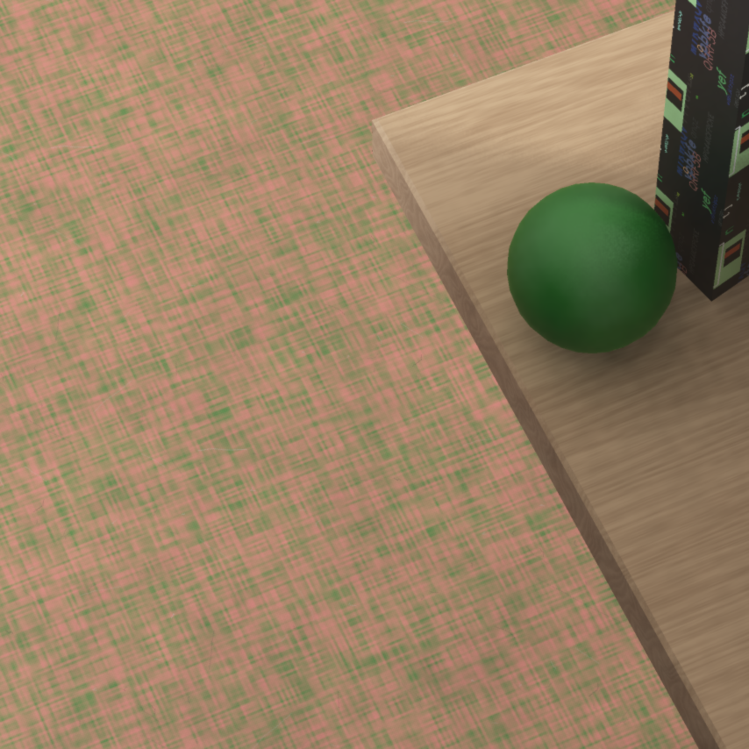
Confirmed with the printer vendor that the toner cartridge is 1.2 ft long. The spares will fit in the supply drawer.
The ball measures 0.2 ft across.
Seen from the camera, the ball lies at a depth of 4.1 ft.
